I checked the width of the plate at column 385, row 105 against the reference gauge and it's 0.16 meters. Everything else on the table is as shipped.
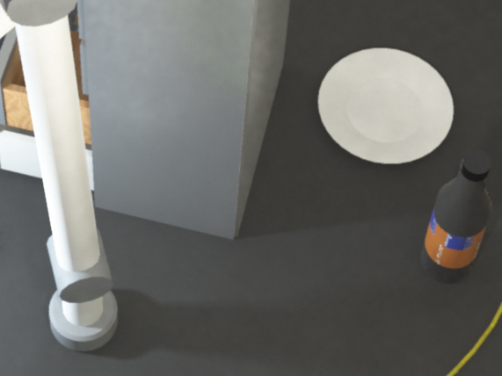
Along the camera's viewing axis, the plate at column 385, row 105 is 2.12 meters out.
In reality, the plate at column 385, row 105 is 0.16 meters wide.
